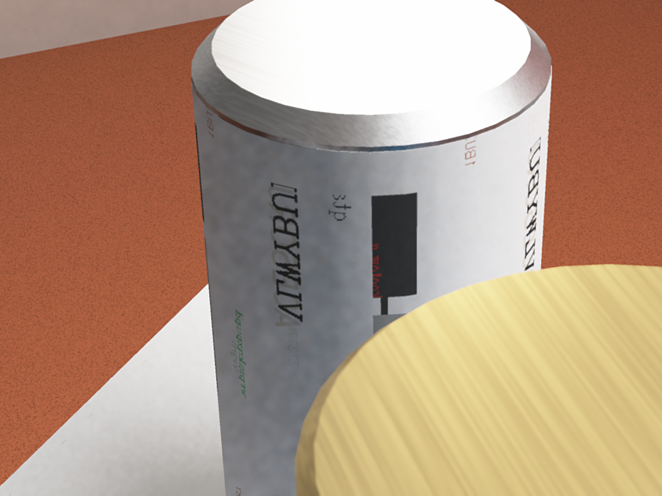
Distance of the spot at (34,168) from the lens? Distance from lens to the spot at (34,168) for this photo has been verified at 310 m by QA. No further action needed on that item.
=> 310 m can't be right. It looks like about 308.4 cm.
